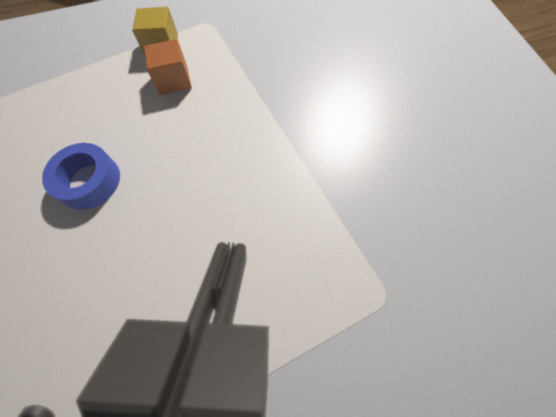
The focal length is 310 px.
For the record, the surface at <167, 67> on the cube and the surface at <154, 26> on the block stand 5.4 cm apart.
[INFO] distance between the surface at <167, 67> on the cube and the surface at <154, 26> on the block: 5.4 cm
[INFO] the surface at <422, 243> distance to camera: 23.6 cm
